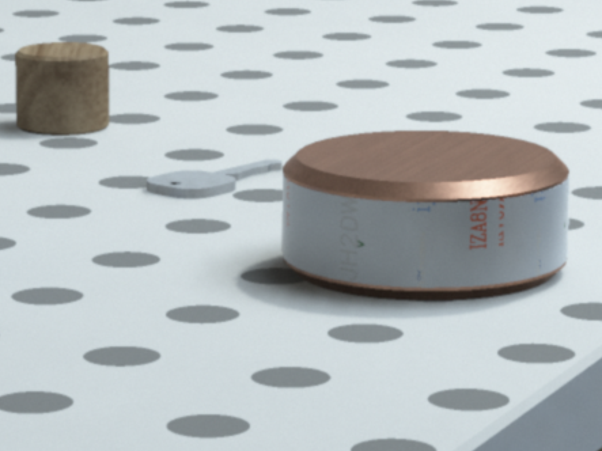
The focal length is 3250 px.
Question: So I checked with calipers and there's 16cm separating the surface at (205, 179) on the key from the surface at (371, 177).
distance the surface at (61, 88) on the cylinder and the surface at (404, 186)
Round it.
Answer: 28cm

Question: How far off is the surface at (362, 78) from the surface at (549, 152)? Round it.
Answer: 33cm

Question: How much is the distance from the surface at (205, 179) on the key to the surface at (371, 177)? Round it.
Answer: 16cm

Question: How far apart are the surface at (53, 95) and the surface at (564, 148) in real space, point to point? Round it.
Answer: 19cm

